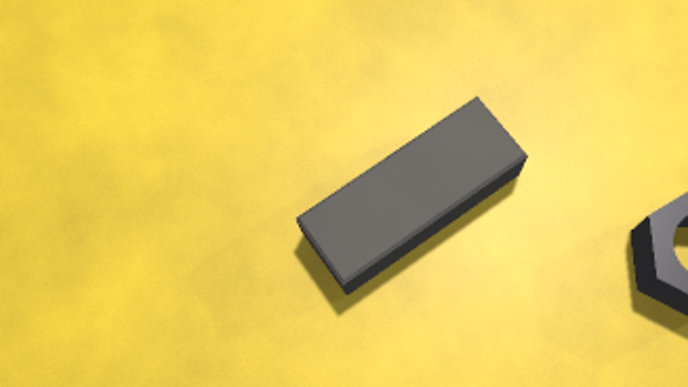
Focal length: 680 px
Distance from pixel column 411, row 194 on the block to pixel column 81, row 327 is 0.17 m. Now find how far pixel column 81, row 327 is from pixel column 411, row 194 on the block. 0.17 m
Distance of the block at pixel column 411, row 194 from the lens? 0.308 m
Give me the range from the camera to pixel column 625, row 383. 0.298 m
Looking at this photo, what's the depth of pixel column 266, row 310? 0.323 m
